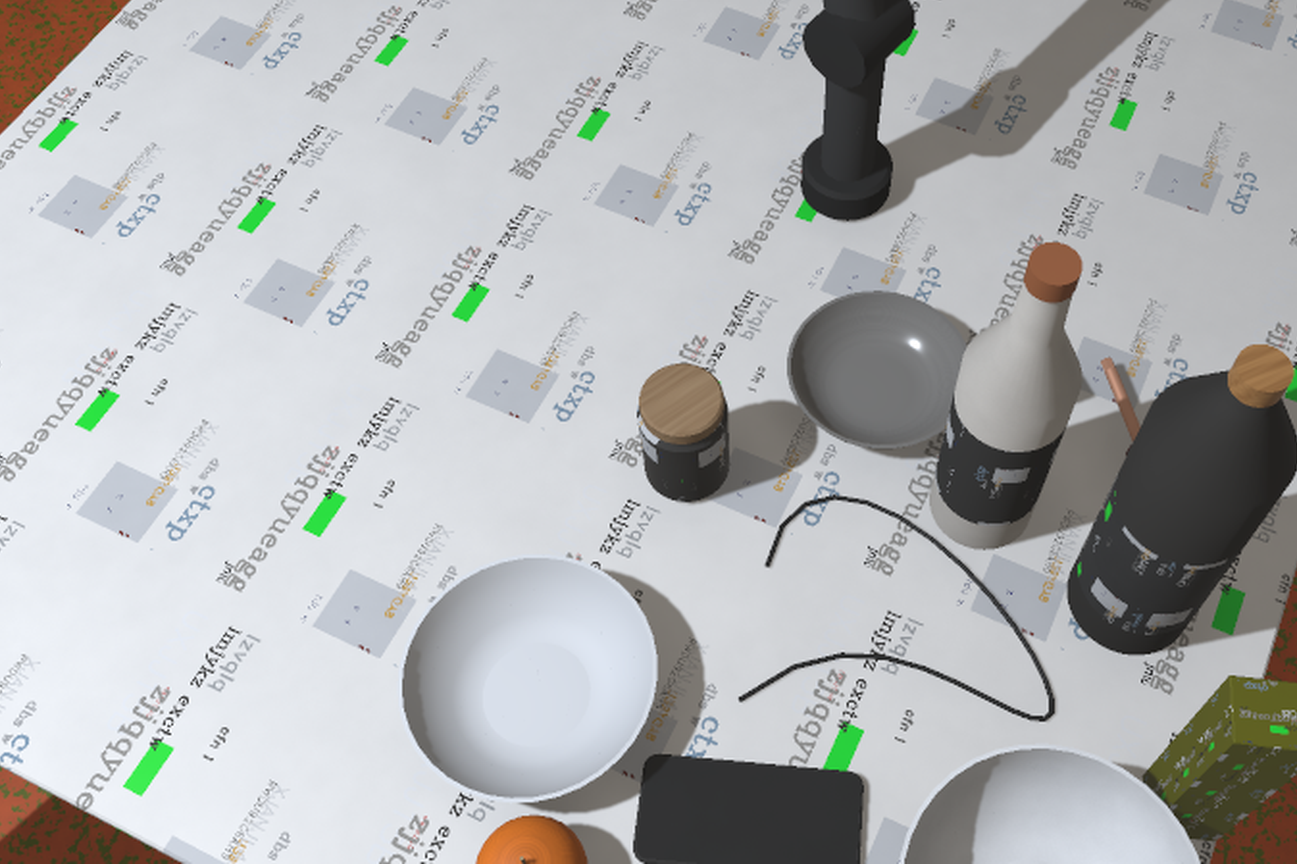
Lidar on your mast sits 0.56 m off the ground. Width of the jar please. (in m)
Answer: 0.062
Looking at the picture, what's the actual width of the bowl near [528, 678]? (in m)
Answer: 0.171
